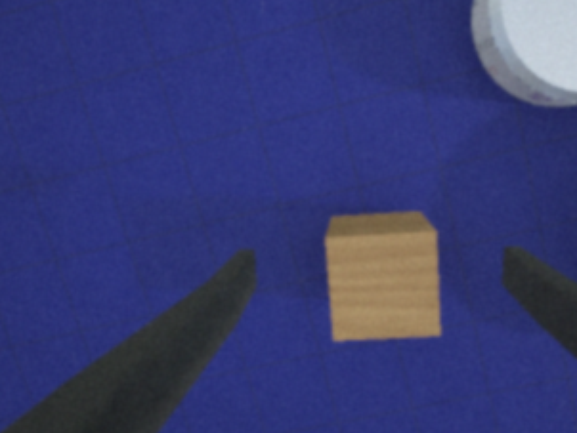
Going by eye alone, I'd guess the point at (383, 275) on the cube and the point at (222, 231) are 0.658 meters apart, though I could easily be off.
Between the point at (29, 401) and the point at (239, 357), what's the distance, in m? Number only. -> 0.129
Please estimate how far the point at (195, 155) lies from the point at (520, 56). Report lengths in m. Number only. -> 0.162
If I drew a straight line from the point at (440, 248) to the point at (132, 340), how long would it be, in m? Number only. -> 0.175
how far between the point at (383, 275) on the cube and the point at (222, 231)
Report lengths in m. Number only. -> 0.096
